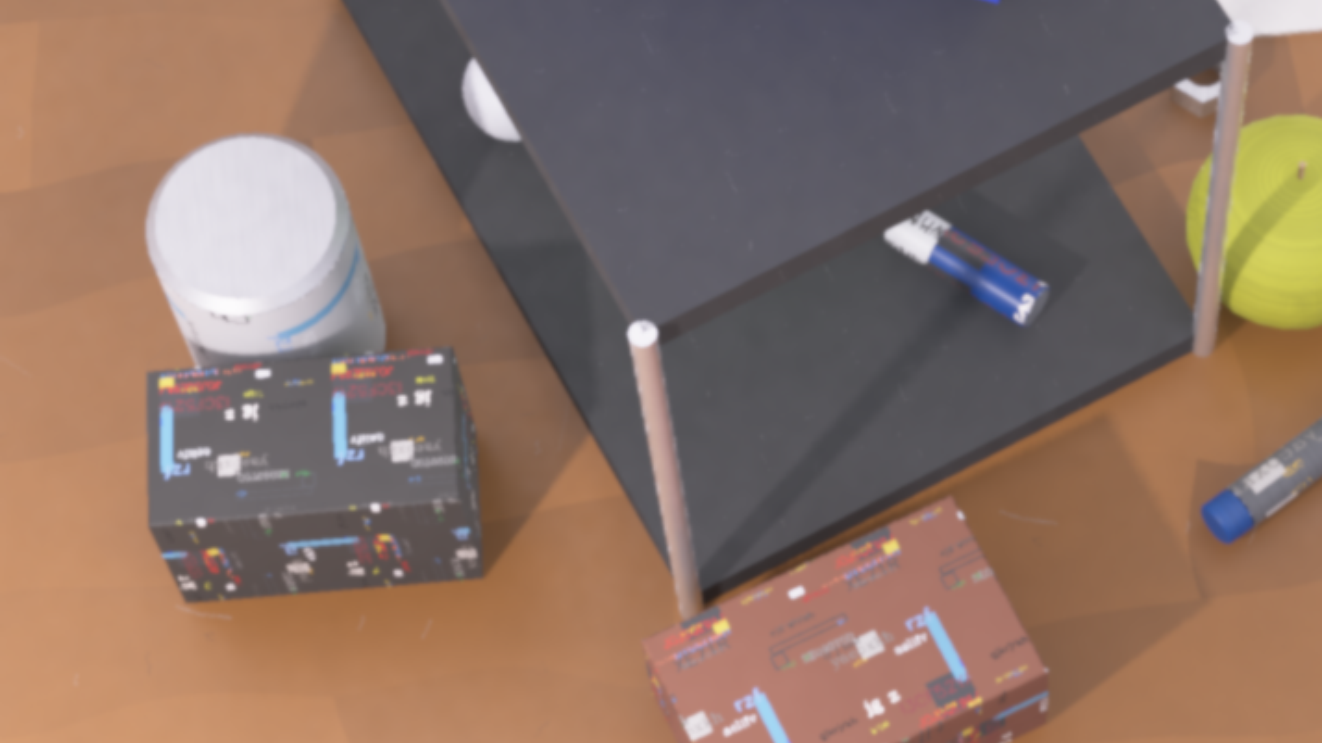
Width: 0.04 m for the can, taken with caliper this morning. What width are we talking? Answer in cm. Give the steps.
Actual size ≈ 4.0 cm, as given
Answer: 4.0 cm
